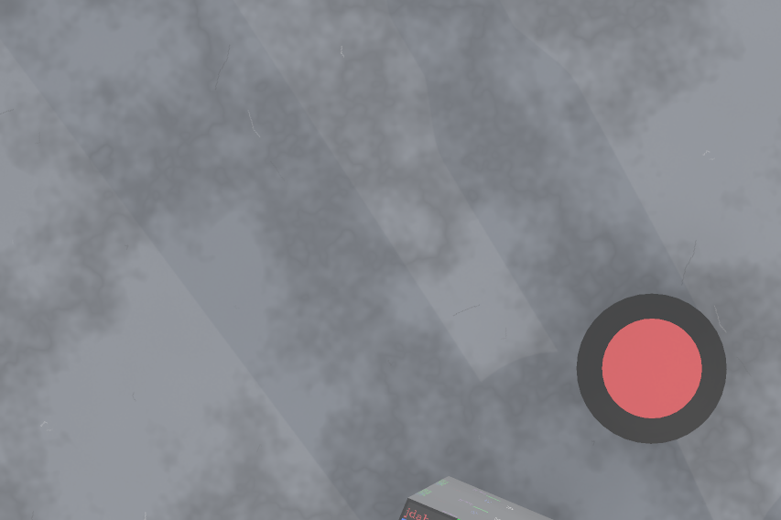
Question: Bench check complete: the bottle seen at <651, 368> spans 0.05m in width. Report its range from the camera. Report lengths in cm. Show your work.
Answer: Physical span = 5.0 cm (given)
Edges: (598, 315), (704, 422)
Span in the image = √((704 − 598)² + (422 − 315)²) = 151 px
Focal length ≈ 3130 px
Distance = focal length × physical span ÷ span in the image = 3130 × 5.0 ÷ 151 = 103.6 cm
